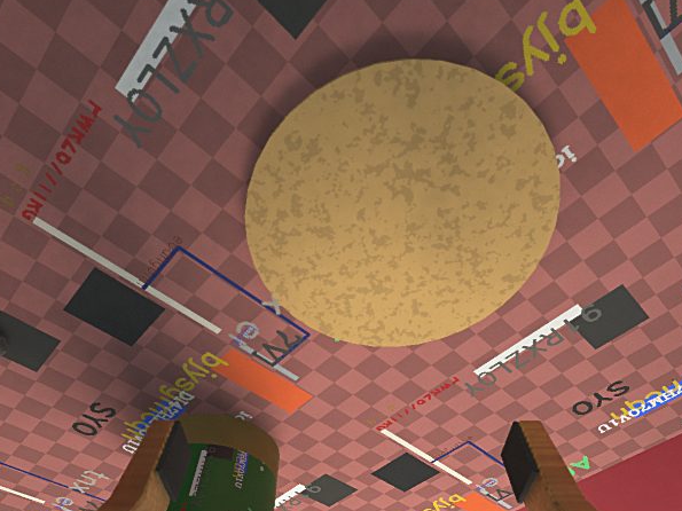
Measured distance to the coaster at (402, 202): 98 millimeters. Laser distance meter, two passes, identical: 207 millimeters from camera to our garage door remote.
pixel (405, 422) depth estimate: 147 millimeters.
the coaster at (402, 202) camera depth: 98 millimeters.
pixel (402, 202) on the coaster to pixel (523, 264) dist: 40 millimeters.
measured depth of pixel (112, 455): 152 millimeters.
